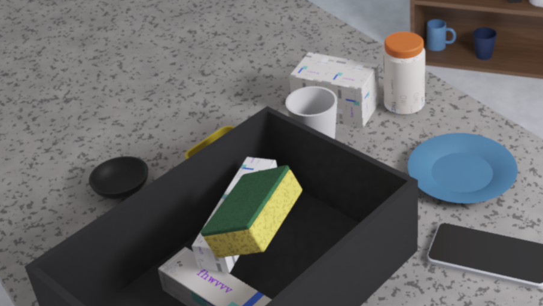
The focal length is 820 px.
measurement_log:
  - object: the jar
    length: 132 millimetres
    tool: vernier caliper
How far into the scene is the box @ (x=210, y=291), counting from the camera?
976 millimetres.

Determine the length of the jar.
132 millimetres.

